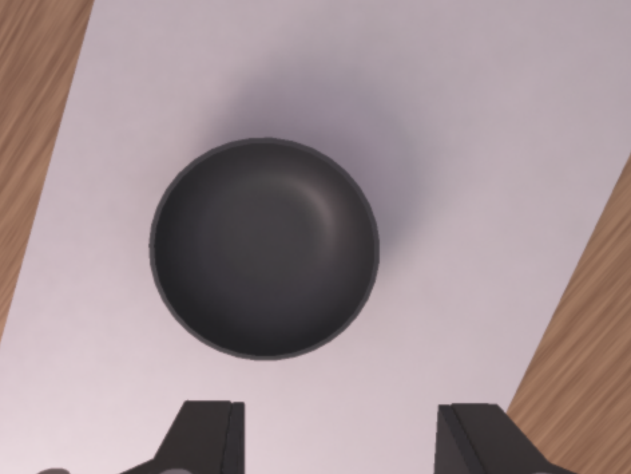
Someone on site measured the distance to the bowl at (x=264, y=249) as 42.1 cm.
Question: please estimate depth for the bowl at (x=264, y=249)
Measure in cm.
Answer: 42.1 cm

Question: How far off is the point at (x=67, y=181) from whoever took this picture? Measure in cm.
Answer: 41.1 cm

